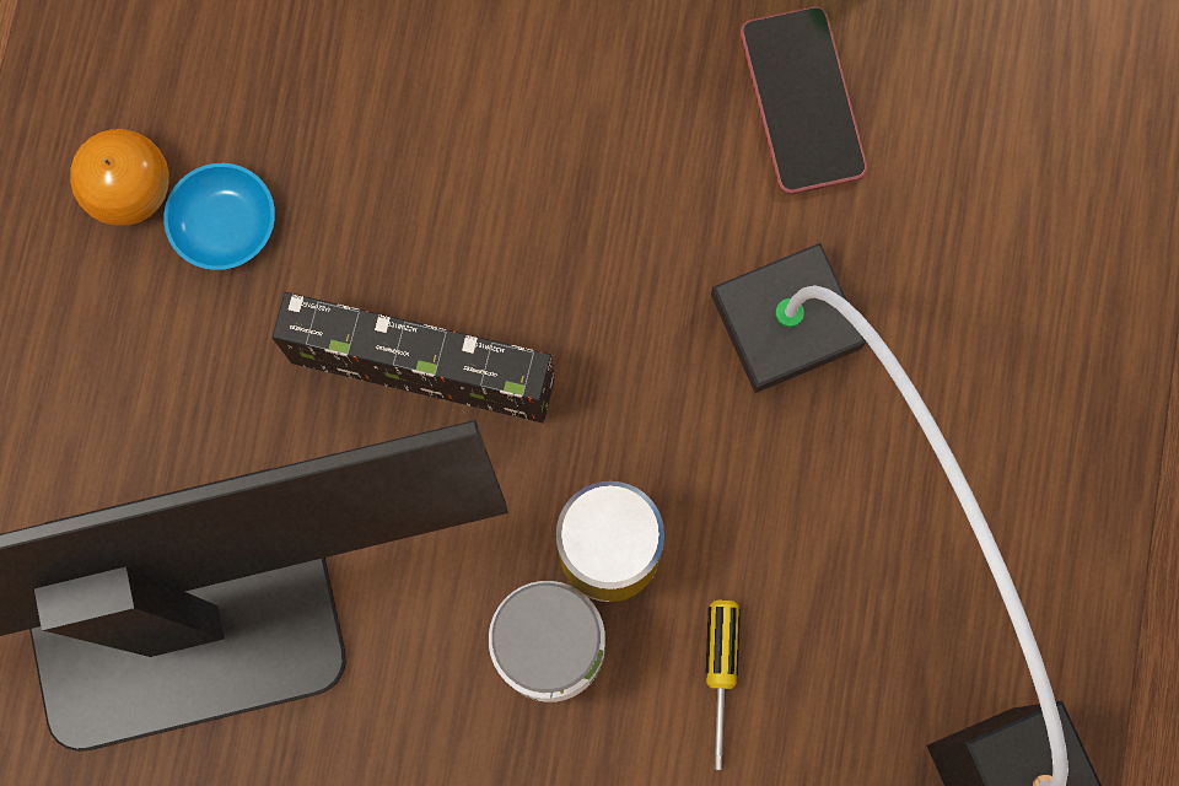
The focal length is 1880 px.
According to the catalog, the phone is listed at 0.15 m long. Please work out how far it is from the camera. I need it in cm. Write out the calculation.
Actual size = 15.0 cm (as stated)
Edges: (781, 14), (825, 187)
Apparent size = sqrt((825 - 781)**2 + (187 - 14)**2) = 179 px
Depth = focal length * actual size / apparent size = 1880 * 15.0 / 179 = 157.5 cm
